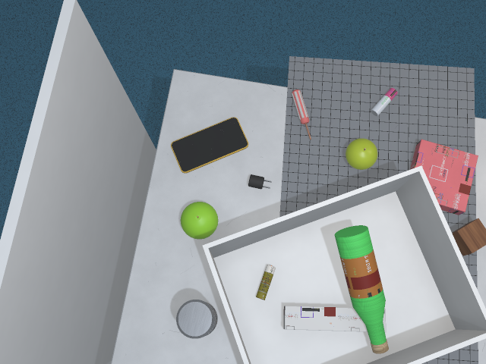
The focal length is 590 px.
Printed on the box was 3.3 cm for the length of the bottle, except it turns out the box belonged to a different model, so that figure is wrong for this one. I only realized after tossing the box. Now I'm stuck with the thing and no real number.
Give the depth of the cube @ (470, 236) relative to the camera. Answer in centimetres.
111.7
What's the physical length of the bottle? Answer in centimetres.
23.7
